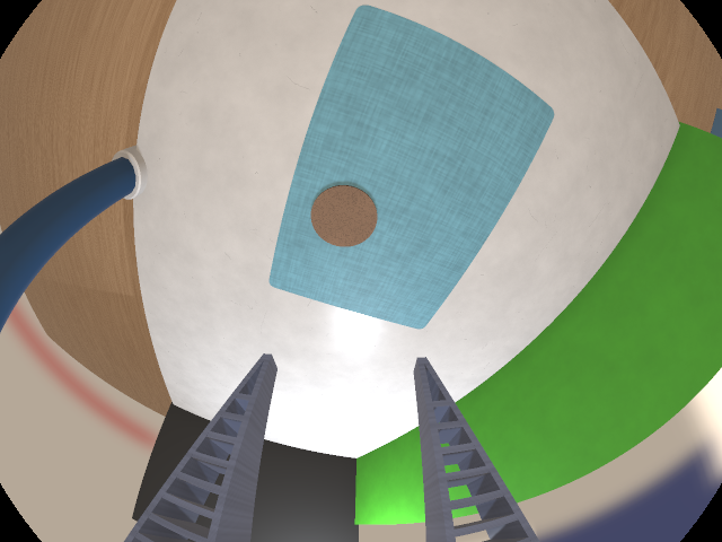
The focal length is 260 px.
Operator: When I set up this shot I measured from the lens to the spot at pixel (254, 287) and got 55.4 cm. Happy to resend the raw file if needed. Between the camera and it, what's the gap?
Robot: 55.4 cm
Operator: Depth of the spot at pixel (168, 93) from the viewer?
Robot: 30.5 cm
